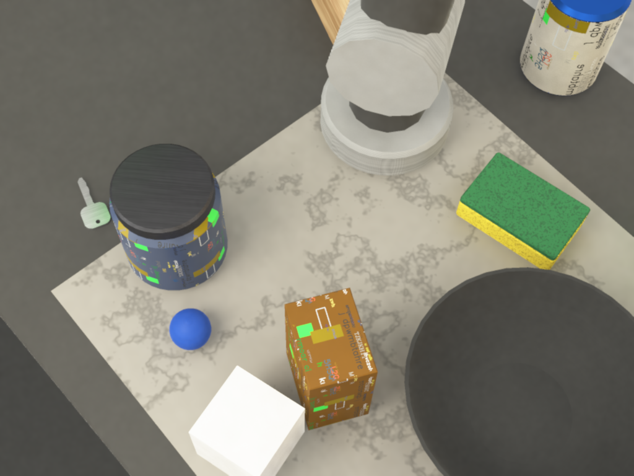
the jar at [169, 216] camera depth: 0.665m
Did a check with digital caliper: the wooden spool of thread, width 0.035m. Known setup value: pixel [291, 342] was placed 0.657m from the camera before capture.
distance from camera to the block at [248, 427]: 0.635m
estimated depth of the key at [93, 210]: 0.779m
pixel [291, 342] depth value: 0.657m
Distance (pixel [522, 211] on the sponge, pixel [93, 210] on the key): 0.366m
